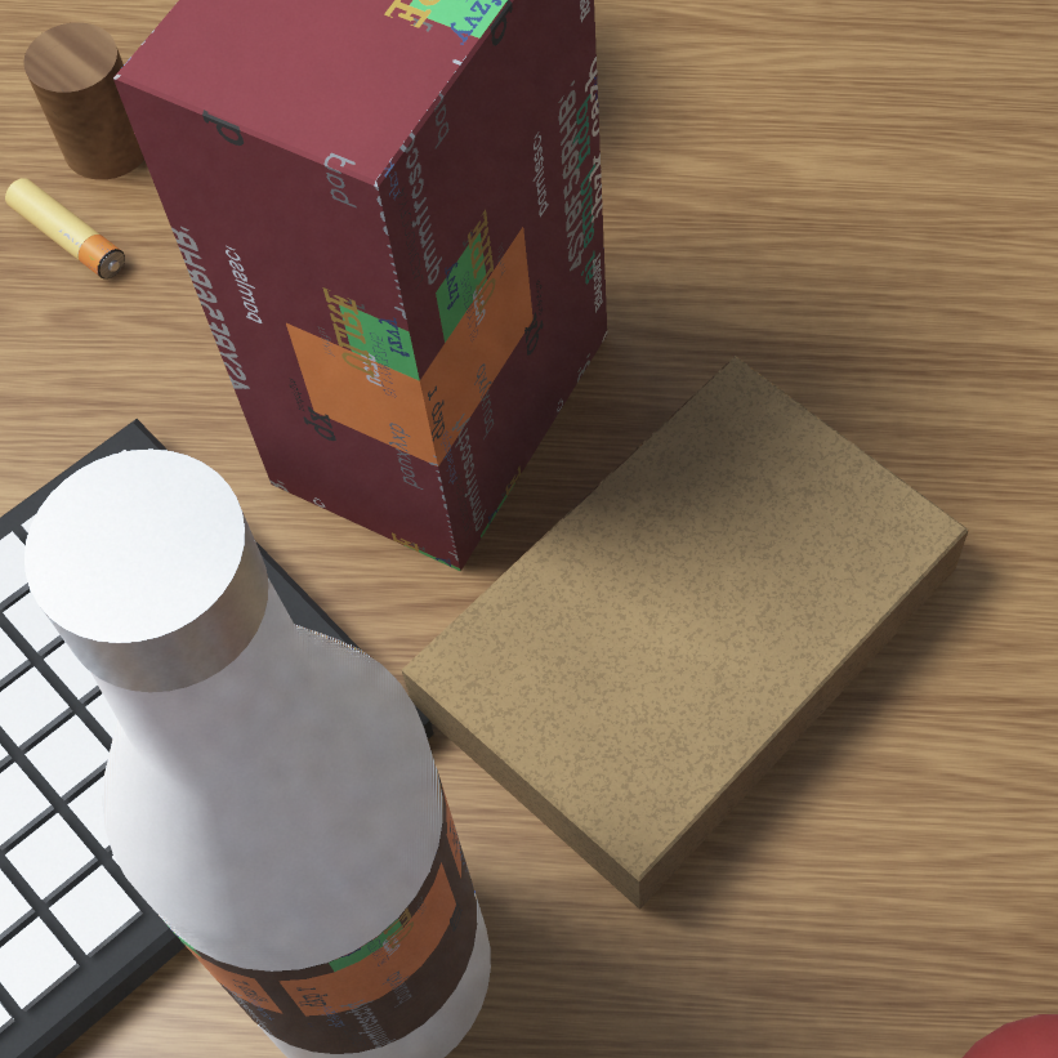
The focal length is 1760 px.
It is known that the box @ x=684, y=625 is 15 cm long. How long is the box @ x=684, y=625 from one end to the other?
15 cm.
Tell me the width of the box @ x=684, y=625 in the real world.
9.7 cm.
